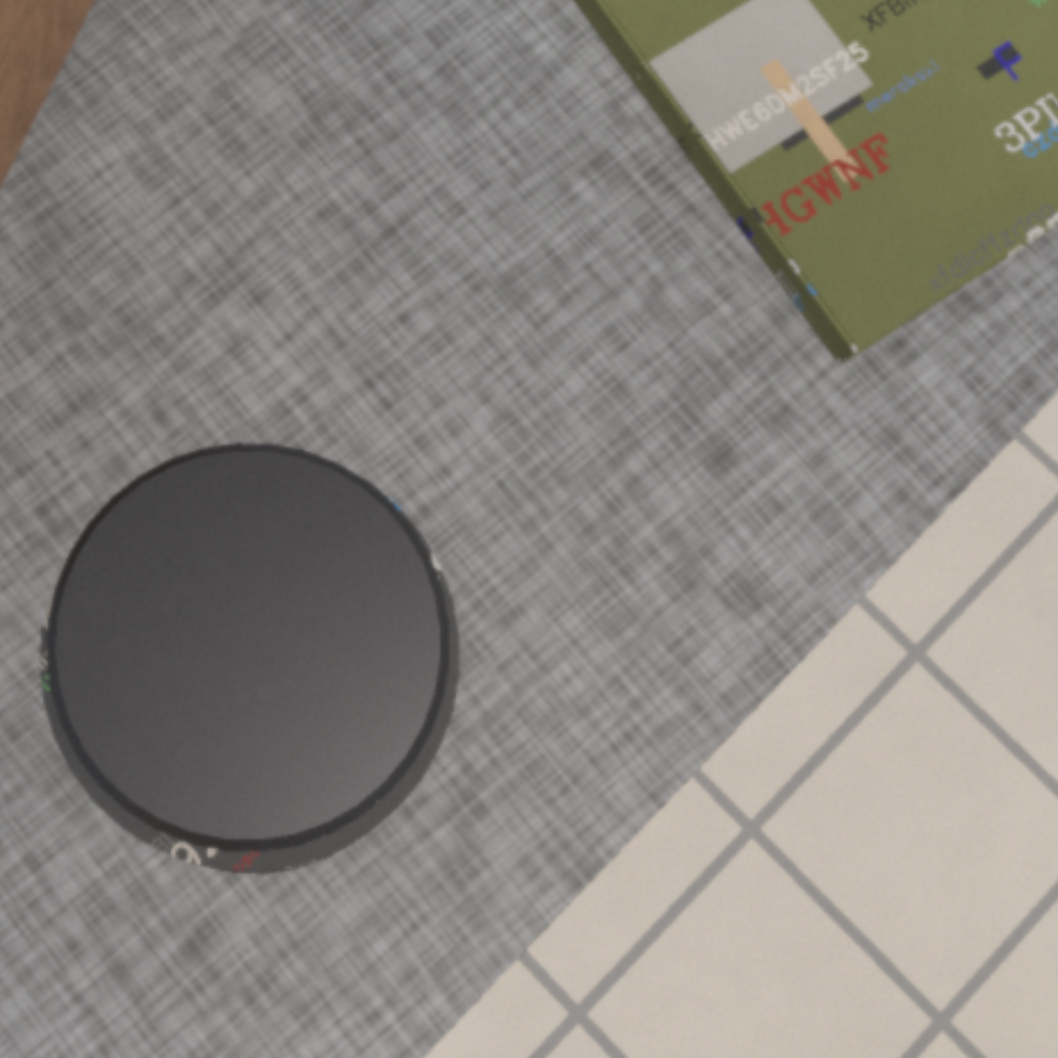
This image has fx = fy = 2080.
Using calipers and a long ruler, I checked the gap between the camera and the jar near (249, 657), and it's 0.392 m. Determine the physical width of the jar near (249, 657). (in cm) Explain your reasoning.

Depth: about 39.2 cm (given)
Edges: (100, 807), (398, 508)
Size in pixels = sqrt((398 - 100)^2 + (807 - 508)^2) = 422 px
Real size = depth * size in pixels / focal length = 39.2 * 422 / 2080 = 8.0 cm
